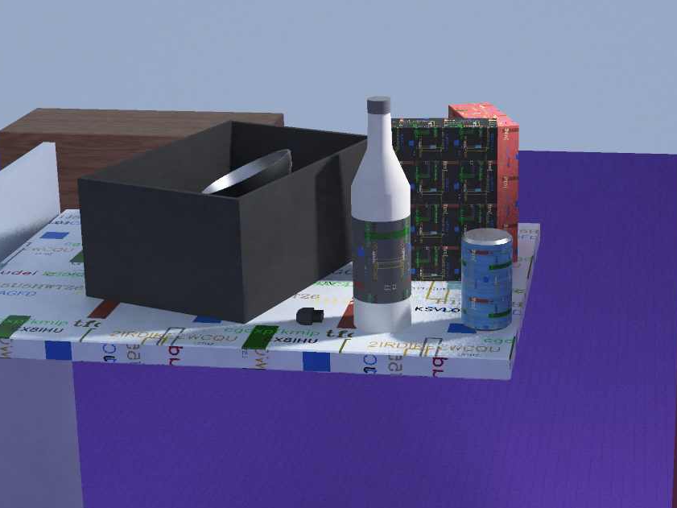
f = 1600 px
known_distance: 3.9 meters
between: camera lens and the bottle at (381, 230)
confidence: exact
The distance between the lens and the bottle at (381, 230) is 3.9 meters.
